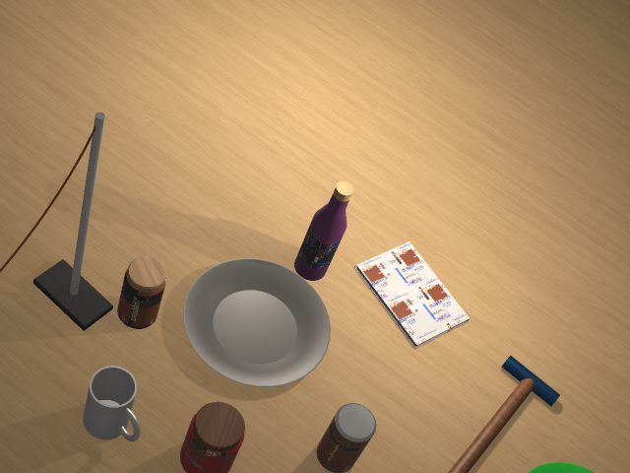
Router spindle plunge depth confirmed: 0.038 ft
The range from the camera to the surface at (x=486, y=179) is 7.4 ft.
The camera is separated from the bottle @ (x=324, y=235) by 6.2 ft.
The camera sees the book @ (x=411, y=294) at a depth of 6.6 ft.
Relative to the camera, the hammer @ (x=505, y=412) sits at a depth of 6.2 ft.
